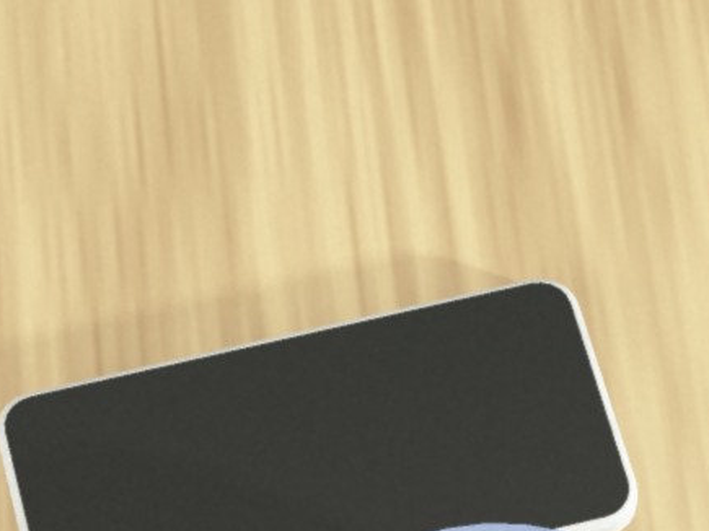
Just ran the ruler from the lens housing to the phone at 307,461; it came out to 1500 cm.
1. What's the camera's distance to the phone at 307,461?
That 1500 cm doesn't fit this picture. I'd estimate 103.2 cm.
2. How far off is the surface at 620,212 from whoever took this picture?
About 107.6 cm.
